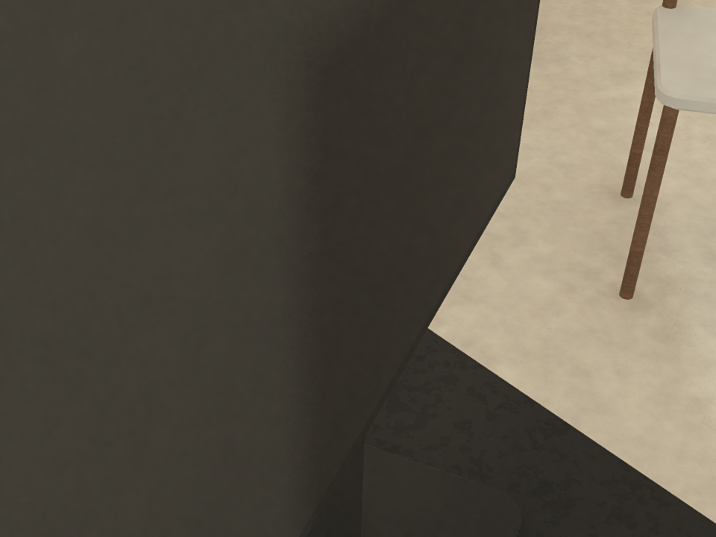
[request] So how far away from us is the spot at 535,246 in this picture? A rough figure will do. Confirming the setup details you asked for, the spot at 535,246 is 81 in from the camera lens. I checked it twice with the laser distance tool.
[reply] 81 in
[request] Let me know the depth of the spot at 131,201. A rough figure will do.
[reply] ~10 in
